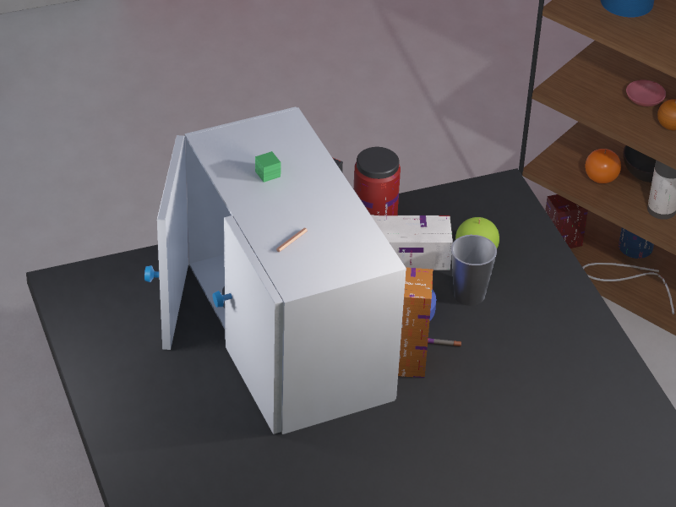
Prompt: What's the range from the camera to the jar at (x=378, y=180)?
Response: Approximately 3.46 metres.

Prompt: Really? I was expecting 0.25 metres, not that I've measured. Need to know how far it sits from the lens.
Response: Looks like 3.46 metres.

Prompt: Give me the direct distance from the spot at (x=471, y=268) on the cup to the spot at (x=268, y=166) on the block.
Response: Approximately 0.42 metres.

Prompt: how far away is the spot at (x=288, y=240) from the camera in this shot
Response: 3.06 metres, roughly.

